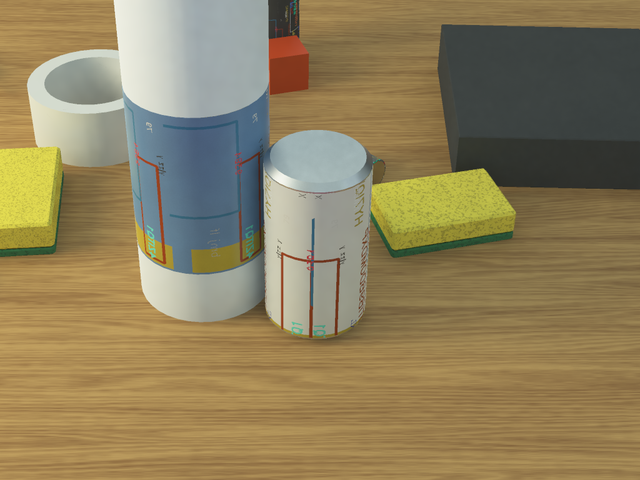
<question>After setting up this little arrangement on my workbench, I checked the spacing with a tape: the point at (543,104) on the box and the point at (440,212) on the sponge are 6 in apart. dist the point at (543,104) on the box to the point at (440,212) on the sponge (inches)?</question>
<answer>6 in.</answer>
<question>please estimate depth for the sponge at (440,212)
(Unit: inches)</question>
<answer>33 in.</answer>
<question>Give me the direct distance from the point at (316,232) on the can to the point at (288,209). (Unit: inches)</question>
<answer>1 in.</answer>
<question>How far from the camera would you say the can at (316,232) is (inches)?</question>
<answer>28 in.</answer>
